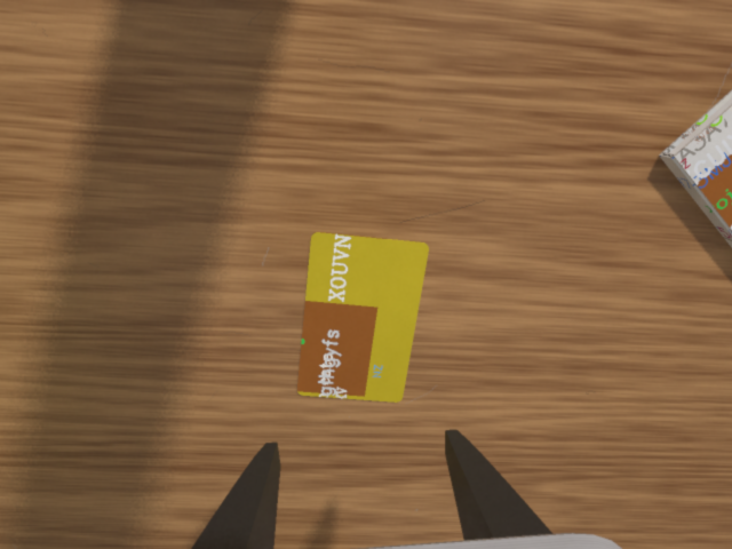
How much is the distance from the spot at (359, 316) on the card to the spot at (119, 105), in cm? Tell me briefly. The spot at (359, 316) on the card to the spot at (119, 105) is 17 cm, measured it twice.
Using the given value, 17 cm.
